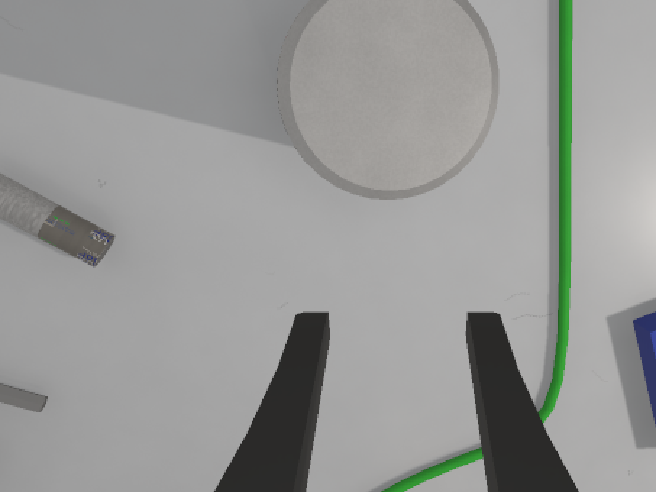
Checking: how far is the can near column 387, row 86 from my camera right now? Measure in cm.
18.2 cm
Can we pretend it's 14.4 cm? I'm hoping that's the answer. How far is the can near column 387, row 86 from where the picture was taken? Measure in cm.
18.2 cm
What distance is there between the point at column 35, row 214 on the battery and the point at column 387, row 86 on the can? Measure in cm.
18.5 cm
